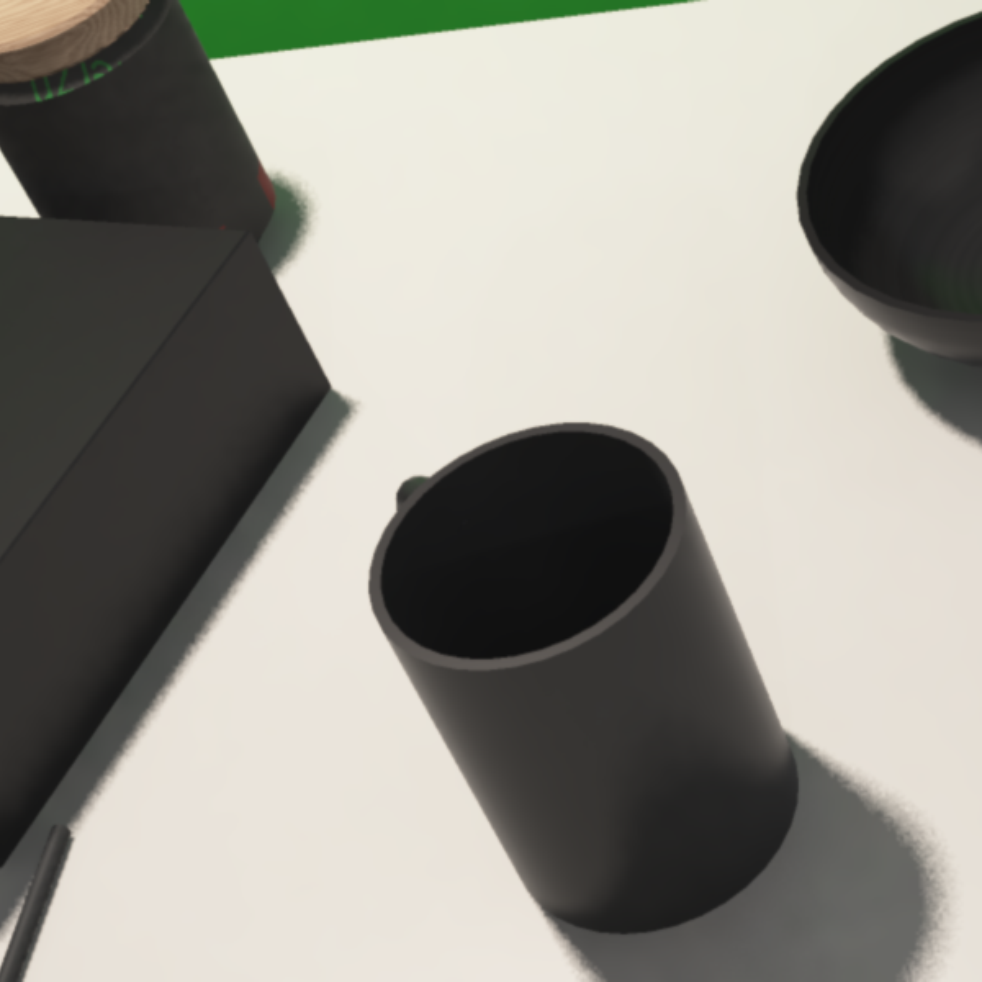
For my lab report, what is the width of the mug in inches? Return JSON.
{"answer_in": 2.9}
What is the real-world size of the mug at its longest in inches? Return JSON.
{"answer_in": 4.9}
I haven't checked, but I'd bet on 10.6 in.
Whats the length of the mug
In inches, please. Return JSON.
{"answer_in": 4.9}
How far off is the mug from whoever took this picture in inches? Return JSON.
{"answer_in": 21.4}
